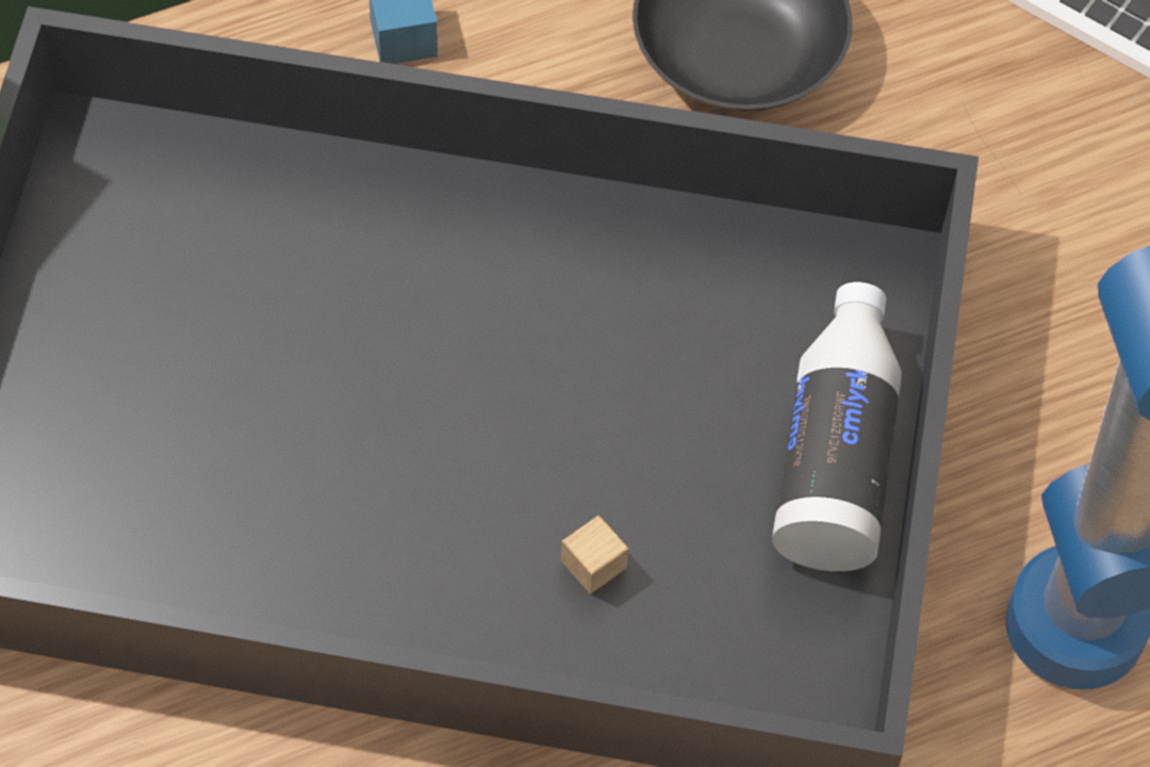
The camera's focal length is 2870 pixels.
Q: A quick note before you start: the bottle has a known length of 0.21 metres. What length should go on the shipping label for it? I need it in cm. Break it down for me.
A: Actual span ≈ 21.0 cm (your figure)
So the length is 21.0 cm.
